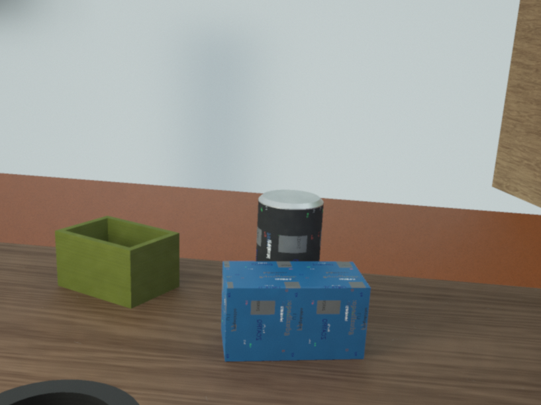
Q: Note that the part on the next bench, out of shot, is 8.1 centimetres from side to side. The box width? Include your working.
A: Depth ≈ 60.7 cm
Opposite edges: (221, 311), (367, 311)
Size in pixels = 367 − 221 = 146 px
Focal length ≈ 690 px
Actual size = depth × size in pixels ÷ focal length = 60.7 × 146 ÷ 690 = 12.8 cm
